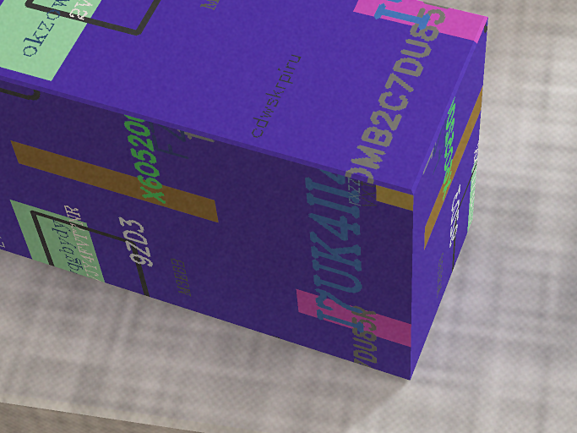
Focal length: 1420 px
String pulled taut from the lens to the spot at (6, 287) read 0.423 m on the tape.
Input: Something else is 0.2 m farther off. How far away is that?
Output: 0.623 m.
